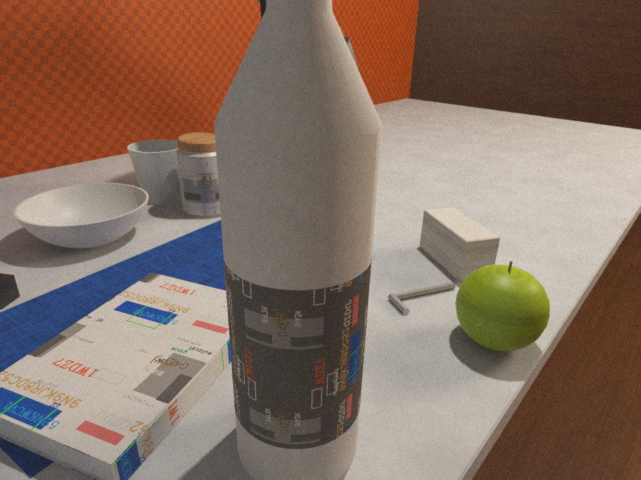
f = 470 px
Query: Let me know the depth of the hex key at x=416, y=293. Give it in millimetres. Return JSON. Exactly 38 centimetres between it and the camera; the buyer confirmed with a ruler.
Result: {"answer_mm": 380}
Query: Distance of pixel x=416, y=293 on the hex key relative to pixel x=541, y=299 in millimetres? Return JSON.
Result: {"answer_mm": 103}
